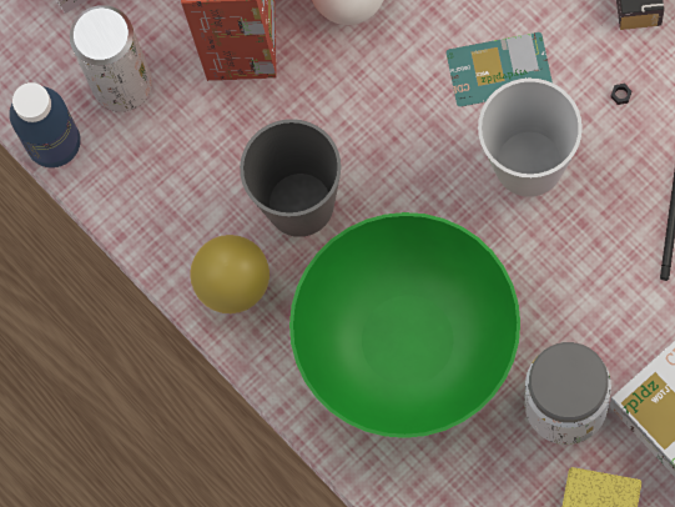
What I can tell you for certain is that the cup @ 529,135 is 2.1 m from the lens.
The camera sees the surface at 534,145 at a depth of 2.1 m.
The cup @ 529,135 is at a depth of 2.1 m.
